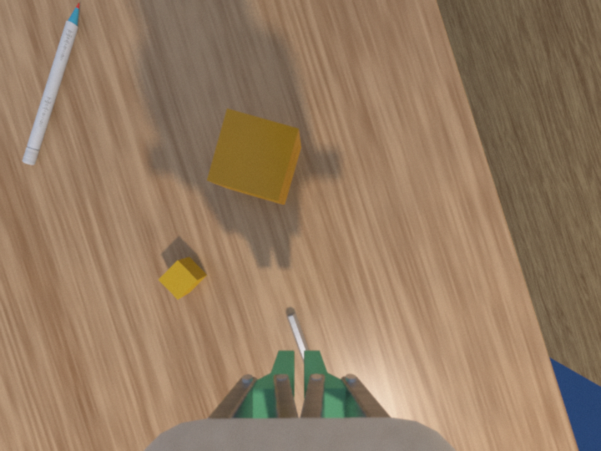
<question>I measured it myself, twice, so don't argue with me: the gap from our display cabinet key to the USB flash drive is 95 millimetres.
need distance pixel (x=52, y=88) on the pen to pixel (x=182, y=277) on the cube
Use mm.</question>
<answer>186 millimetres</answer>
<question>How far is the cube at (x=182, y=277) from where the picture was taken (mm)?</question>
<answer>216 millimetres</answer>
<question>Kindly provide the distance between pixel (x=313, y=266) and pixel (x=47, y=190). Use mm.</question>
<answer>228 millimetres</answer>
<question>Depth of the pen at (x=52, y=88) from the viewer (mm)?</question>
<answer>232 millimetres</answer>
